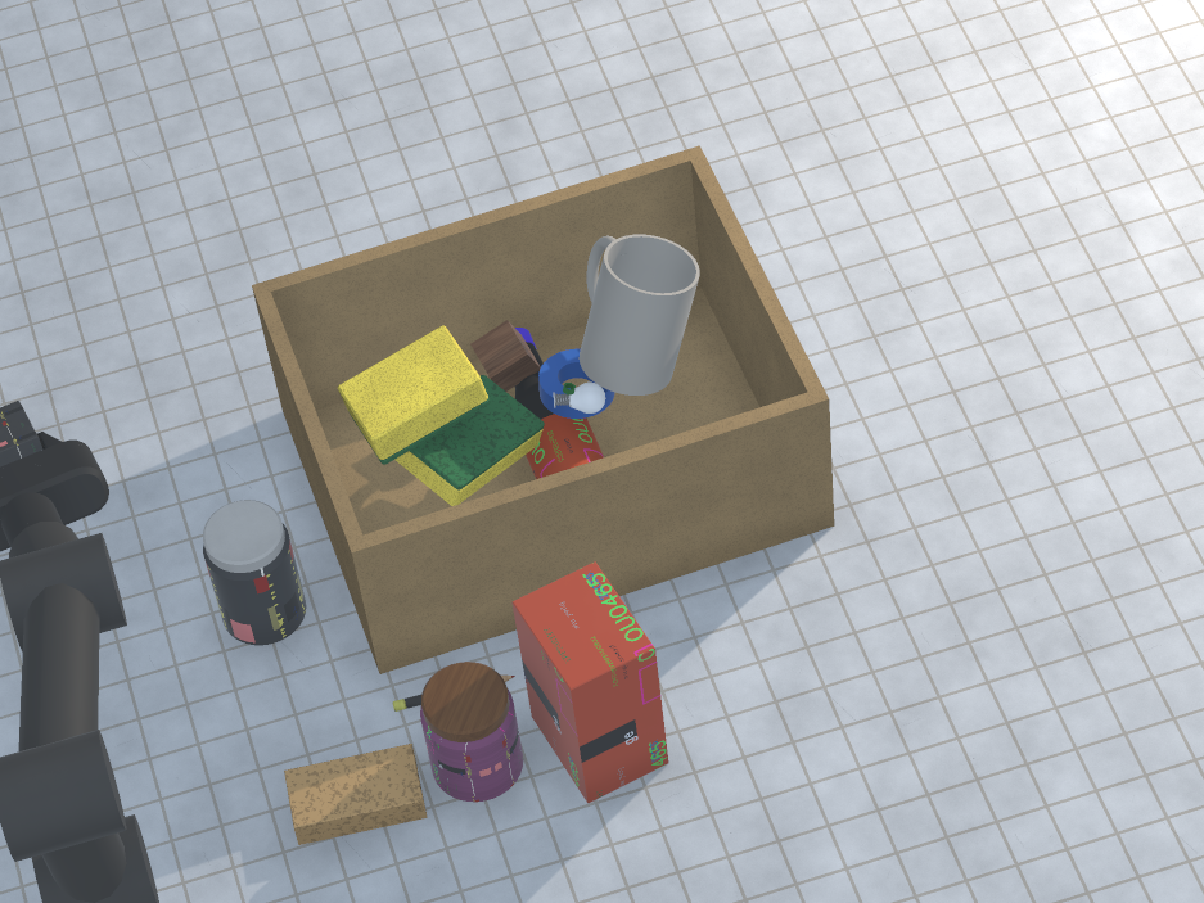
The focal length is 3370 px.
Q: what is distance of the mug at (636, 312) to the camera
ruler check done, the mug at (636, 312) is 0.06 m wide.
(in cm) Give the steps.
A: Real span = 6.0 cm (given)
Opposite edges: (593, 303), (685, 326)
Span in pixels = √((685 − 593)² + (326 − 303)²) = 95 px
Distance = focal length × real span ÷ span in pixels = 3370 × 6.0 ÷ 95 = 212.8 cm
